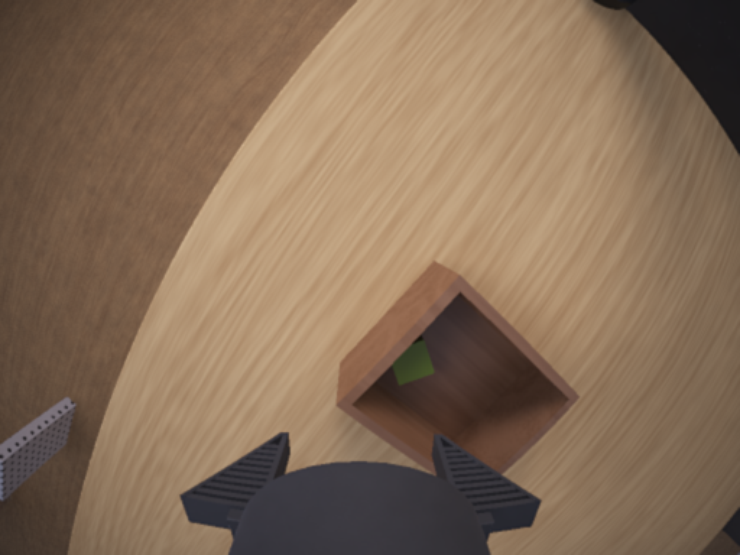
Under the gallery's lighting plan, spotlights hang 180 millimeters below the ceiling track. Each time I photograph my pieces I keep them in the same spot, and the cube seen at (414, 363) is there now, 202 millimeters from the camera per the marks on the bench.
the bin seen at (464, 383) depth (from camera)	228 millimeters
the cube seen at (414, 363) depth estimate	202 millimeters
